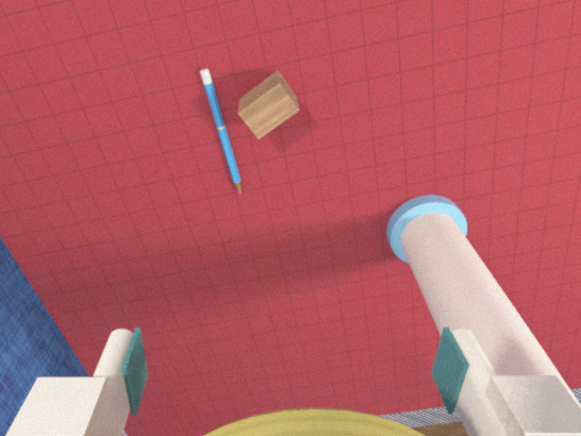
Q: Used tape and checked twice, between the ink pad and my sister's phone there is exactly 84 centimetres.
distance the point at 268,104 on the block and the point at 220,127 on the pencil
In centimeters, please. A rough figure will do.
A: 7 centimetres.
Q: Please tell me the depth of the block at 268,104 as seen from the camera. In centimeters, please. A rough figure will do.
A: 40 centimetres.
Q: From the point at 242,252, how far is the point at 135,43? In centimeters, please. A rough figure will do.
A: 27 centimetres.
